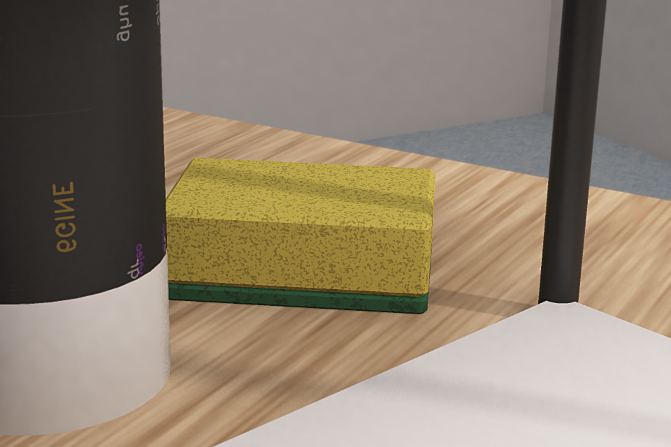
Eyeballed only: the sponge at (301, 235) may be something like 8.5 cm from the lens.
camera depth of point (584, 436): 34.2 cm
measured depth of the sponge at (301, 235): 42.5 cm
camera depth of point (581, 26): 39 cm
